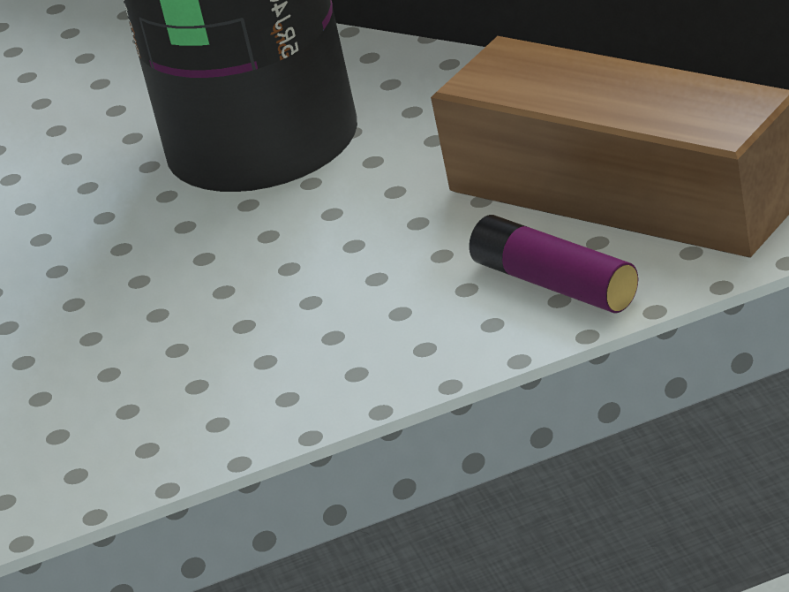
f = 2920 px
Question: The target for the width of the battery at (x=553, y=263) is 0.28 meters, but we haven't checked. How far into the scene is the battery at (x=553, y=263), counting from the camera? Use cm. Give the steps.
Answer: Actual size: about 1.4 cm
Opposite edges: (545, 287), (562, 238)
Apparent size = sqrt((562 - 545)^2 + (287 - 238)^2) = 52 px
Distance = focal length * actual size / apparent size = 2920 * 1.4 / 52 = 78.6 cm
